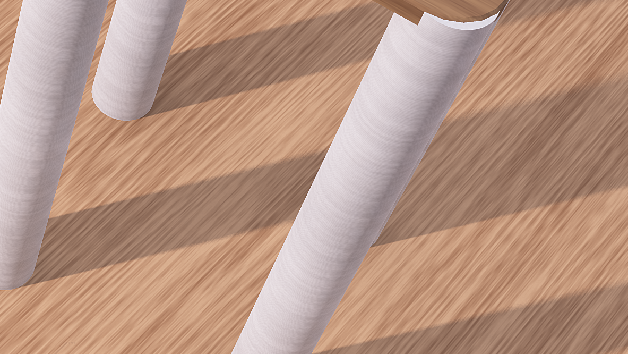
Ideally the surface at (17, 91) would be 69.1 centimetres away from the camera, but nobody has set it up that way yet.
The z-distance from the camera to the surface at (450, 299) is 75.6 centimetres.
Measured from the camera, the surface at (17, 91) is 60.7 centimetres away.
